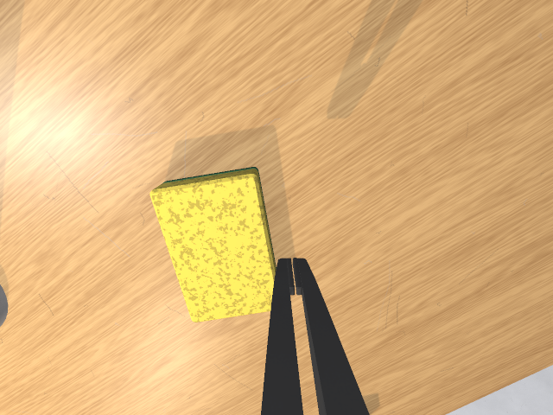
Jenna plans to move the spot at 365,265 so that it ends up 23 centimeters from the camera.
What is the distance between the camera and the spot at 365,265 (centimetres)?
21.5
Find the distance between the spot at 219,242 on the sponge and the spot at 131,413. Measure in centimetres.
22.7
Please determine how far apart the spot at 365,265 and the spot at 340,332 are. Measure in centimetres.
7
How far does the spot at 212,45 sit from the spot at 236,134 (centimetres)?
5.3
